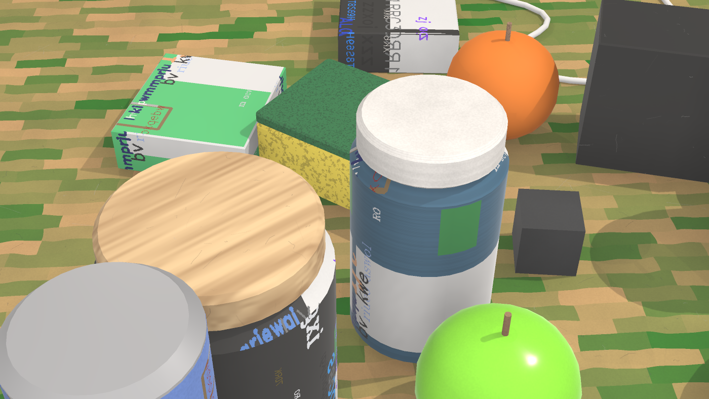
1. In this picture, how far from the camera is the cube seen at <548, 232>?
42.4 cm
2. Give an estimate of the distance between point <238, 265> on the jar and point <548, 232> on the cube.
18.6 cm
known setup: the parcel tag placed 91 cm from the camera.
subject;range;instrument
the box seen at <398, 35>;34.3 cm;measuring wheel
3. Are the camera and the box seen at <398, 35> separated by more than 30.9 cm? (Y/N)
Y
